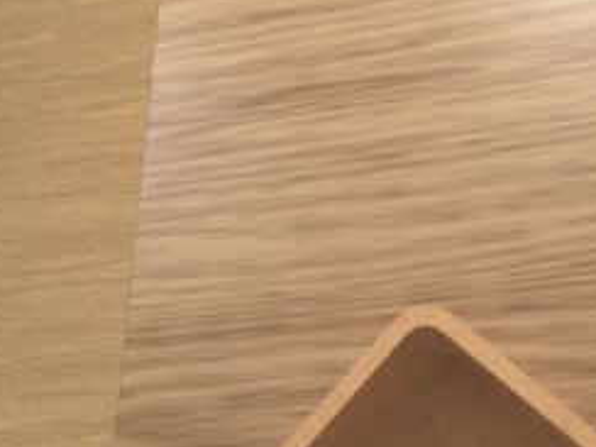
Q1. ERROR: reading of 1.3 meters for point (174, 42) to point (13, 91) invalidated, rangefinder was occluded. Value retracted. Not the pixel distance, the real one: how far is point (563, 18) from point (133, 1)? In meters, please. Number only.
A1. 1.271

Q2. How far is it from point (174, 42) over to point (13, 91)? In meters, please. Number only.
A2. 1.193

